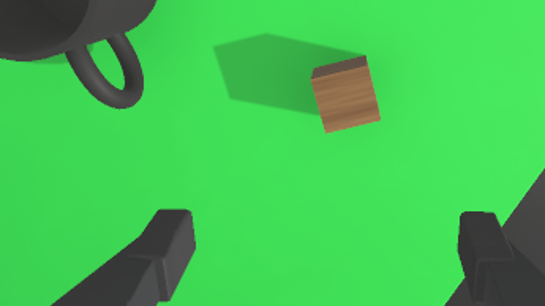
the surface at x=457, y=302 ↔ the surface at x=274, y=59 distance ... 49 inches
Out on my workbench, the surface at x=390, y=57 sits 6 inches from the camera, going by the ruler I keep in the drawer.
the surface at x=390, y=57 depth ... 6 inches
